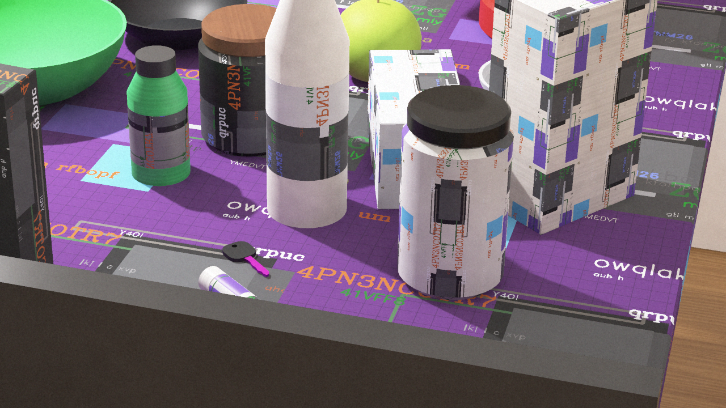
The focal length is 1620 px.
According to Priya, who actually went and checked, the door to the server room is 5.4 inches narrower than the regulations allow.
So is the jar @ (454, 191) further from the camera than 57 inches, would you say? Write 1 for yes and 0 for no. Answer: 0
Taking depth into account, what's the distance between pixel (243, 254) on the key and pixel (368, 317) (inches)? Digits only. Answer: 4.5
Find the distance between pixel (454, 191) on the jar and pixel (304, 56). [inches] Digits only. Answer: 5.9
